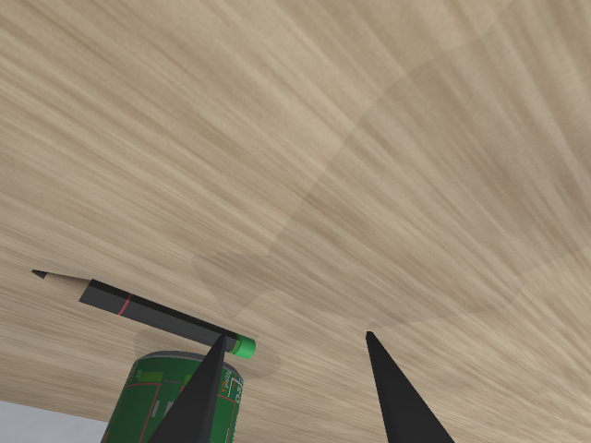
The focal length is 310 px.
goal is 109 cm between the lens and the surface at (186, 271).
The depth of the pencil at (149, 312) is 12 cm.
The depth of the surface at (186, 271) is 11 cm.
